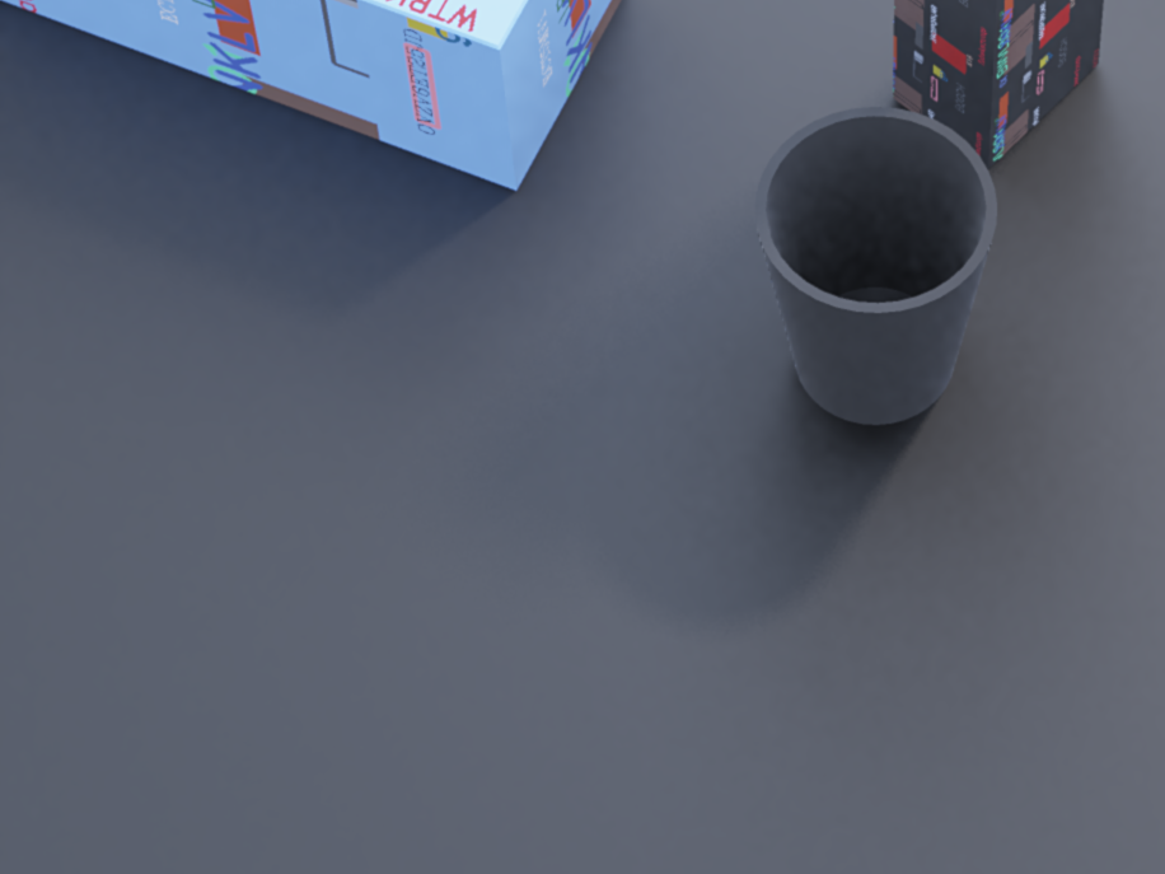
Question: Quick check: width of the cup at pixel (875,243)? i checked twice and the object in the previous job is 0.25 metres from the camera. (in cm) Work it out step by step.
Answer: Depth: about 122.4 cm
Edges: (757, 229), (974, 294)
Apparent size = sqrt((974 - 757)^2 + (294 - 229)^2) = 227 px
Focal length: about 4580 px
True size = depth * apparent size / focal length = 122.4 * 227 / 4580 = 6.1 cm
